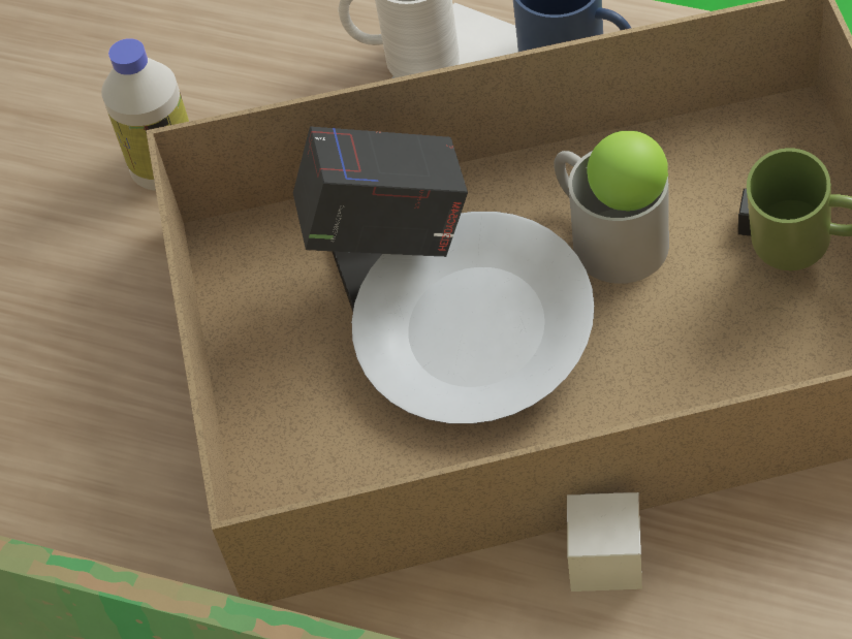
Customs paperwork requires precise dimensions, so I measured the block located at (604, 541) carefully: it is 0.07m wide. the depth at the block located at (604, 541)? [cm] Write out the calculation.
Physical size: about 7.0 cm (from the question)
Endpoints: (567, 543), (639, 540)
Size in pixels = sqrt((639 - 567)^2 + (543 - 540)^2) = 72 px
Focal length: about 1870 px
Depth = focal length * physical size / size in pixels = 1870 * 7.0 / 72 = 181.8 cm
